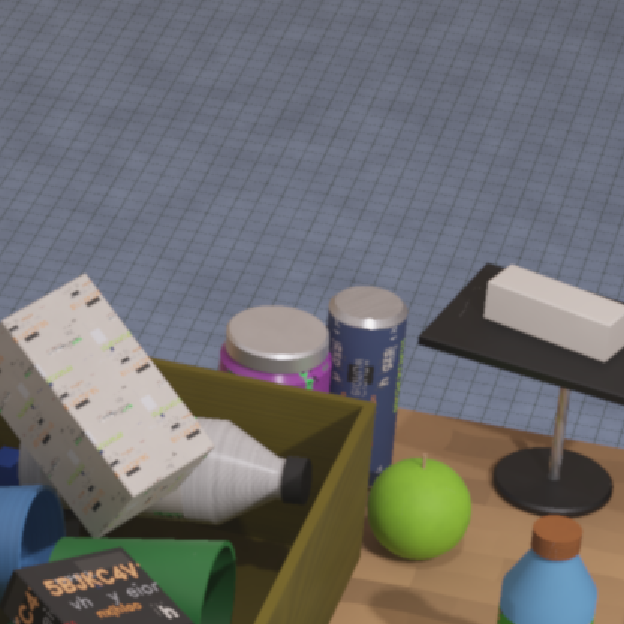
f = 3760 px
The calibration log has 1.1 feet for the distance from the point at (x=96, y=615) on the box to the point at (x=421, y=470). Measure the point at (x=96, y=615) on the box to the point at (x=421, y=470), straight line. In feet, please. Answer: 1.1 feet.
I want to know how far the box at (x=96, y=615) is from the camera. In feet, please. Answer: 7 feet.
